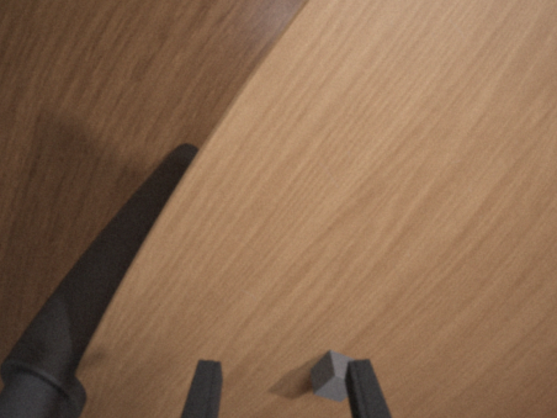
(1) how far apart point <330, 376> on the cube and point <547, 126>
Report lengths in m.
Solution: 0.229 m
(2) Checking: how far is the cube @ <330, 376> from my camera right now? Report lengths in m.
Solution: 0.231 m
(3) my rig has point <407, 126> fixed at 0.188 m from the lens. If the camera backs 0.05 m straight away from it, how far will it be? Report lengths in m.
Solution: 0.238 m
